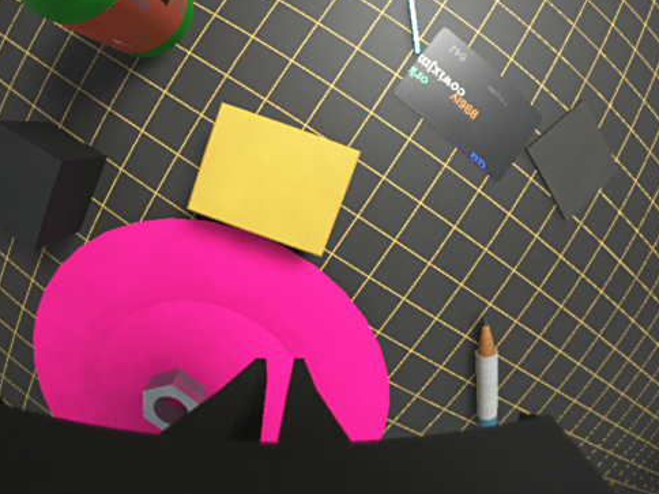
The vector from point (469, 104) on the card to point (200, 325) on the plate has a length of 21 cm.
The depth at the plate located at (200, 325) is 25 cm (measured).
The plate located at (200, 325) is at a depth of 25 cm.
